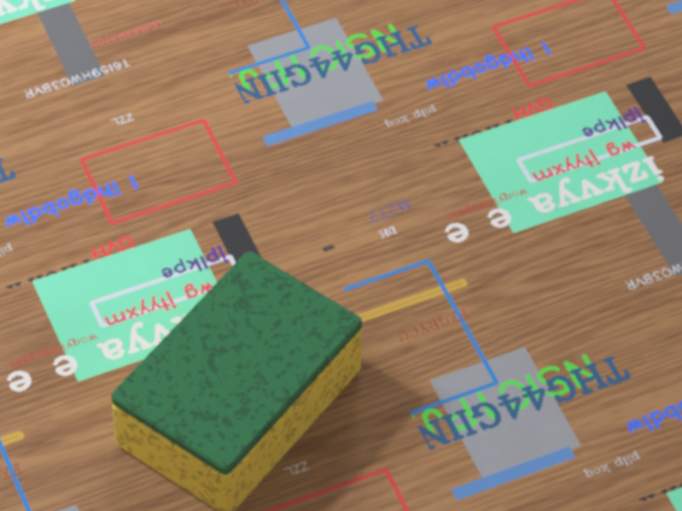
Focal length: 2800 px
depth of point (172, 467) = 119.4 cm
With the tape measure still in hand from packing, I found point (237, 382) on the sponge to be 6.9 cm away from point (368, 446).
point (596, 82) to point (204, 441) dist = 29.6 cm
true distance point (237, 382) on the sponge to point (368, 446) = 6.9 cm
